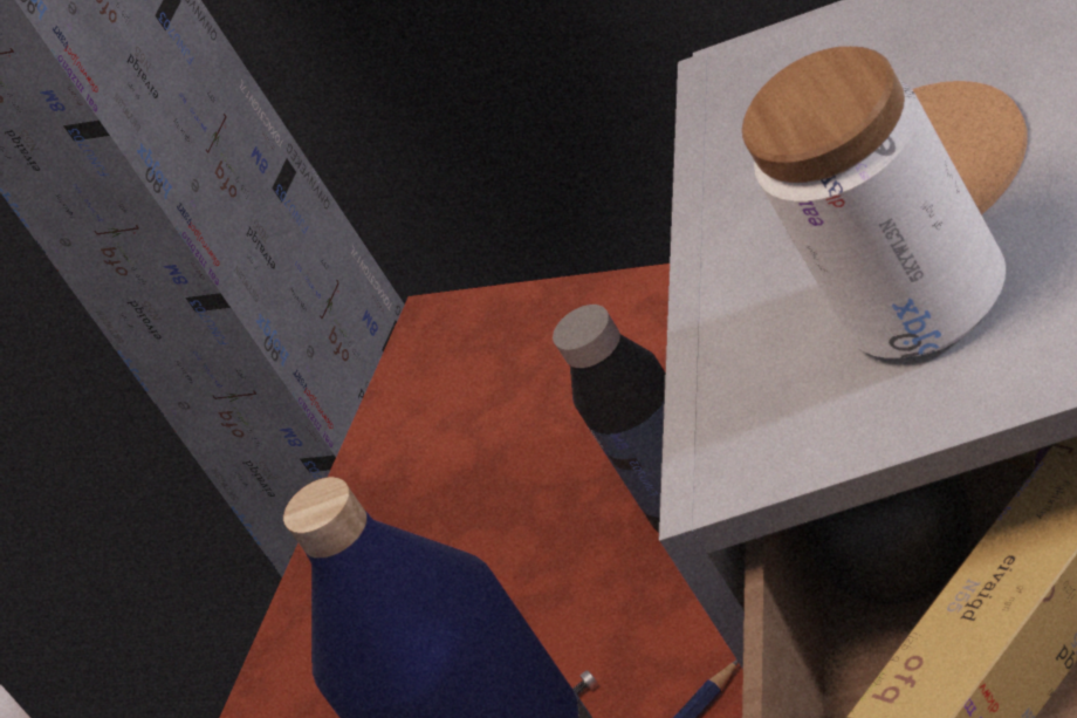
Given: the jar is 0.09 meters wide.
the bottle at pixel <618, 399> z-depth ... 2.79 meters.
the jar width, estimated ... 0.09 meters.
